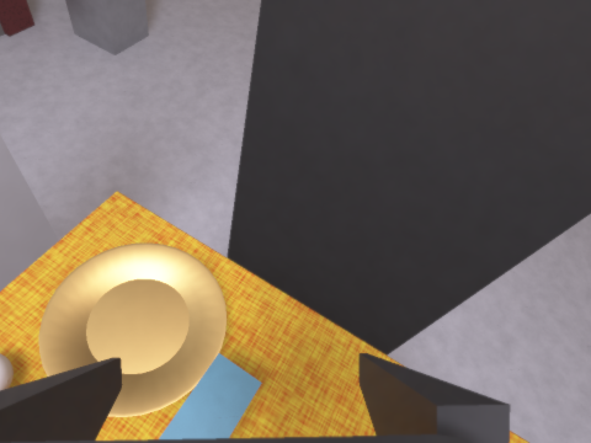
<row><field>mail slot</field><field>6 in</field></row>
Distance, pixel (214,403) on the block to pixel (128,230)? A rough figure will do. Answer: Roughly 9 in in a straight line.
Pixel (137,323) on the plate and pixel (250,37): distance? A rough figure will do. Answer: ~93 in
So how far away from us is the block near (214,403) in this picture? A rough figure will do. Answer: Roughly 12 in from the viewpoint.
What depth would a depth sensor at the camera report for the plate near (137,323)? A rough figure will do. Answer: The plate near (137,323) sits about 15 in away.
